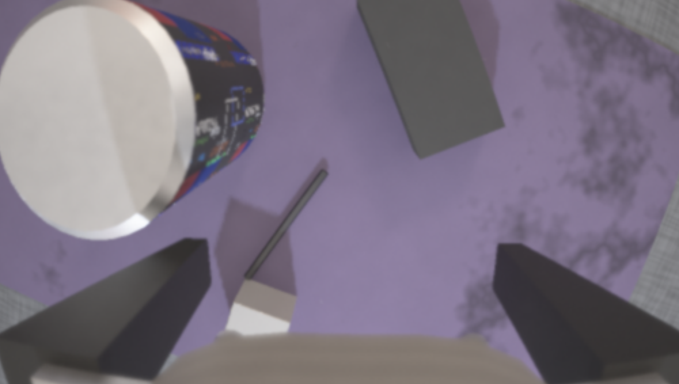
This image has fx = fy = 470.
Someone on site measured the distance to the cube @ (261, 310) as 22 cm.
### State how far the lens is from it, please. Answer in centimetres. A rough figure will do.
22 cm

